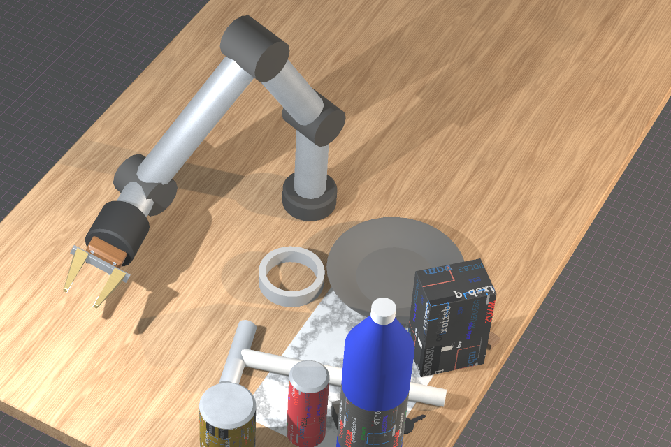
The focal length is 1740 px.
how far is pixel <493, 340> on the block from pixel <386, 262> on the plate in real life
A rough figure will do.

0.2 m

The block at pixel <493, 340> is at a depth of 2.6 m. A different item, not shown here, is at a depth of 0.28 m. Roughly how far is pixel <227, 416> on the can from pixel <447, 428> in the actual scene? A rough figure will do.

0.3 m

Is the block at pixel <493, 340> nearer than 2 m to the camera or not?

No

